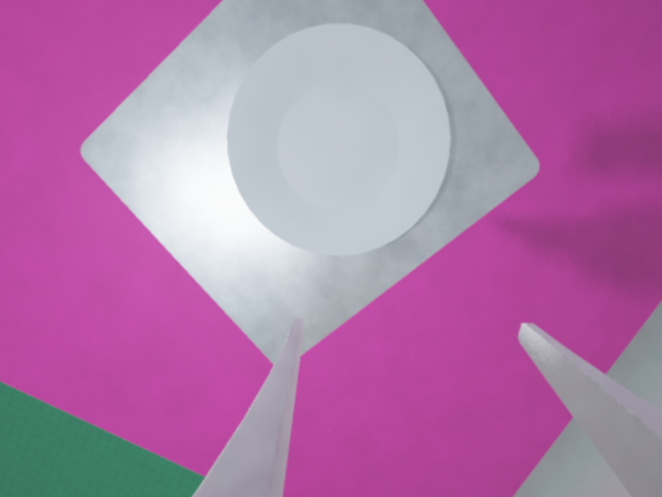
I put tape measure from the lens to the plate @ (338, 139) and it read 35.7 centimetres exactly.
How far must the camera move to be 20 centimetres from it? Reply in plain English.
That would be 15.7 centimetres.
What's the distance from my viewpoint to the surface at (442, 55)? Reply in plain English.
The range from the camera to the surface at (442, 55) is 33.7 centimetres.
